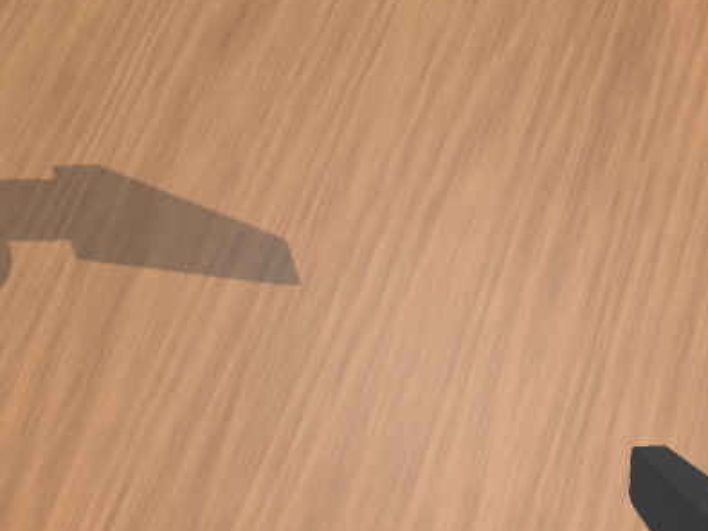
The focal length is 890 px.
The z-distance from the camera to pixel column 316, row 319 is 8 in.
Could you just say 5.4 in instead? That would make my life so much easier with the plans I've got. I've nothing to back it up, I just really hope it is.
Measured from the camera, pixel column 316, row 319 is 8 in away.
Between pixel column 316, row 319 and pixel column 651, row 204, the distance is 3.3 in.
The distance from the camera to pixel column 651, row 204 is 8.5 in.
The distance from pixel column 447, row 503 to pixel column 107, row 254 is 3.8 in.
